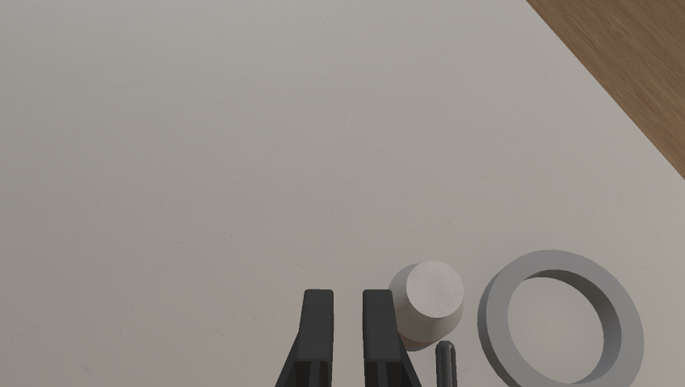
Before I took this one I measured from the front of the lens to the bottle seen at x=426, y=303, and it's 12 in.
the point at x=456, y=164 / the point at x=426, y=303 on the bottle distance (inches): 9
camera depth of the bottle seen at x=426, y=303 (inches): 12
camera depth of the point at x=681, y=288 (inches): 17.4
